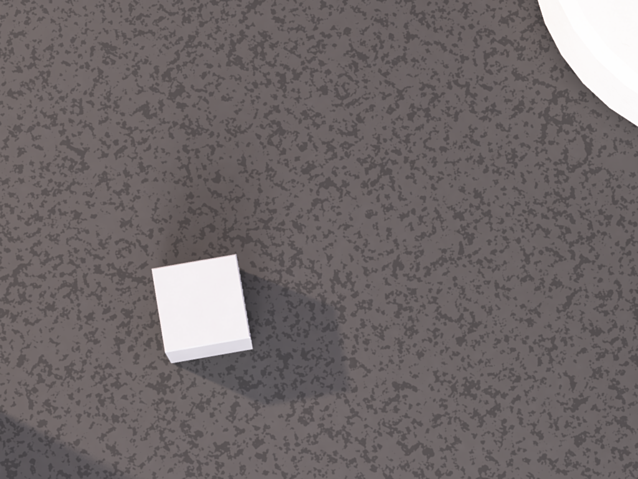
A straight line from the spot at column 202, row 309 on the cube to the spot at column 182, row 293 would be 8mm long.
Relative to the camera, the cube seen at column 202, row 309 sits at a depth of 540mm.
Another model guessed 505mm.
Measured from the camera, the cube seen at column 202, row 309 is 540mm away.
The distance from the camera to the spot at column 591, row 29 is 552mm.
